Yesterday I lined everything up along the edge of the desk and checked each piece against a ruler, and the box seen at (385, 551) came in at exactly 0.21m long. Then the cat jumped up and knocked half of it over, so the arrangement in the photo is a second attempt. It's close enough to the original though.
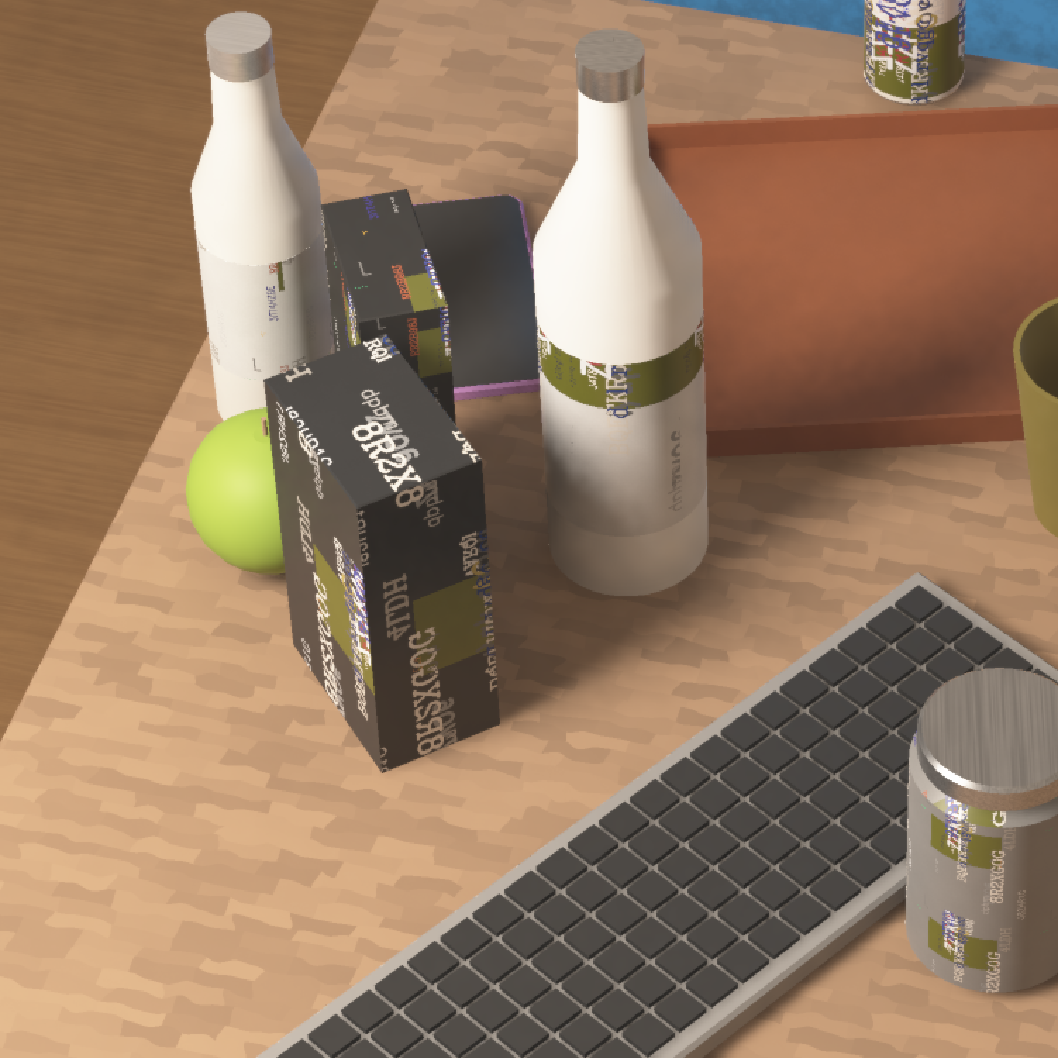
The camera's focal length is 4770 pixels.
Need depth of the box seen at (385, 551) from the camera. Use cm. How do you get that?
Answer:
Physical size ≈ 21.0 cm (as stated)
Edges: (363, 342), (410, 761)
Size in the image = √((410 - 363)² + (761 - 342)²) = 422 px
Depth = focal length × physical size / size in the image = 4770 × 21.0 / 422 = 237.4 cm
